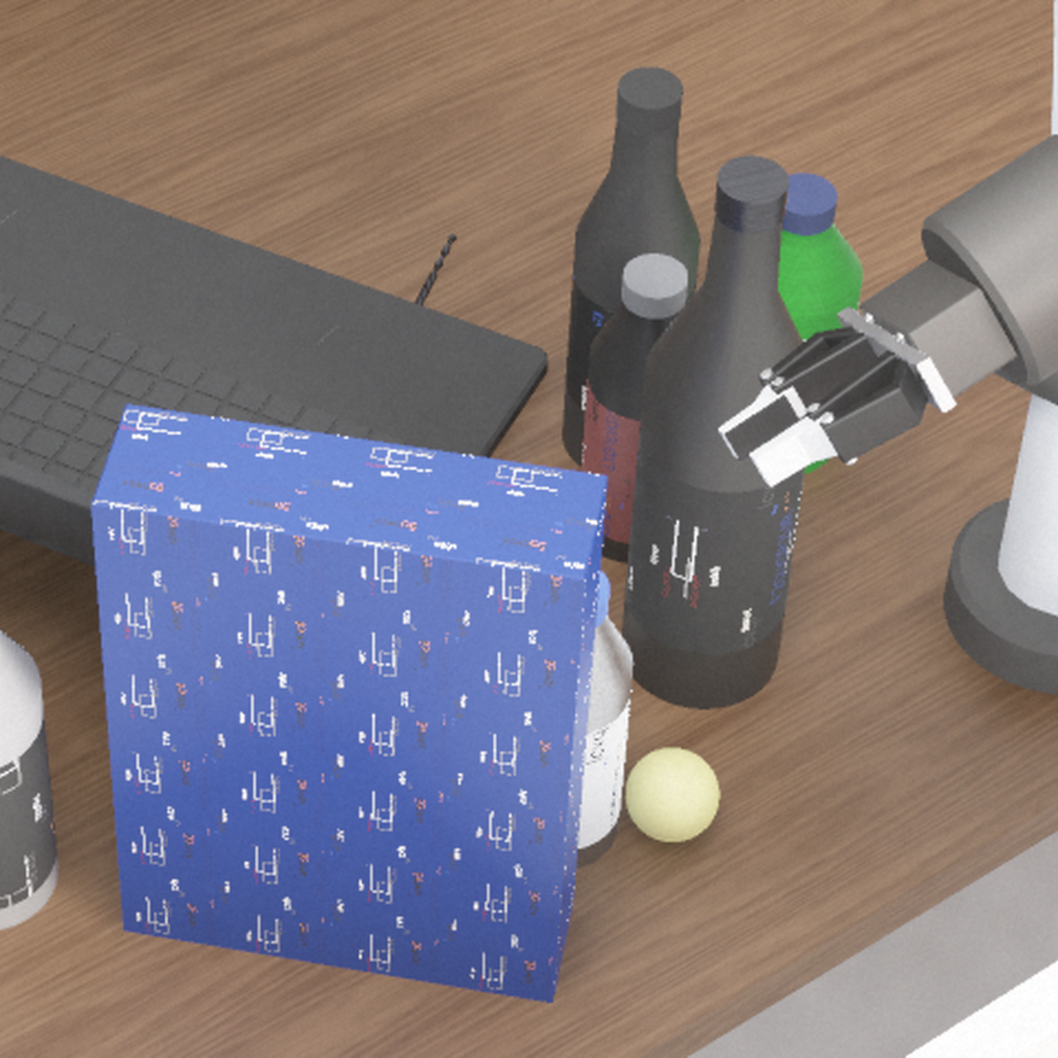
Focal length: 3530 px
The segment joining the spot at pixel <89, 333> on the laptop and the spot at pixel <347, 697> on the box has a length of 0.45 metres.
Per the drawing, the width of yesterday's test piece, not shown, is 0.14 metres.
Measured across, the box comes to 0.2 metres.
